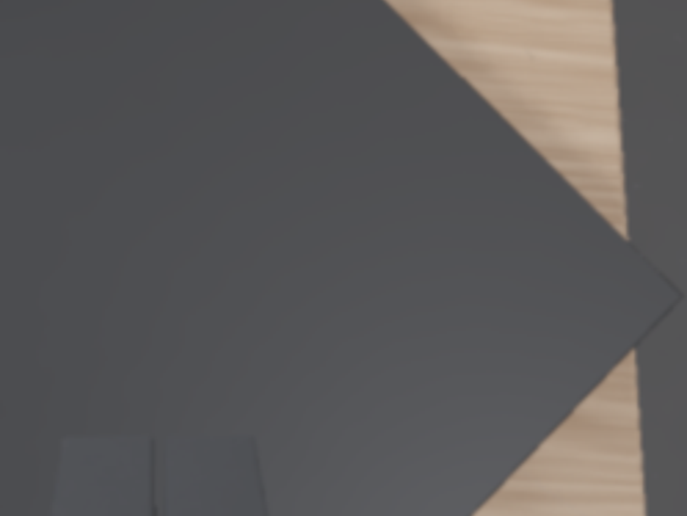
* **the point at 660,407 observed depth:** 94.2cm.
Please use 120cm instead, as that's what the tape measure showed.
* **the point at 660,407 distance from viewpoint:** 120cm.
